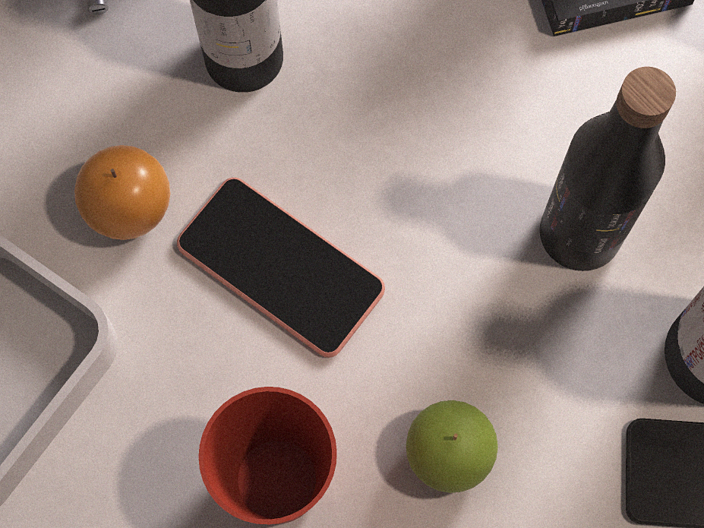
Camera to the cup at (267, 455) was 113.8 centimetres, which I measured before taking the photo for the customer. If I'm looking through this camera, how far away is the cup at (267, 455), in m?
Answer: 1.138
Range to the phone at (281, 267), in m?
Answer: 1.187
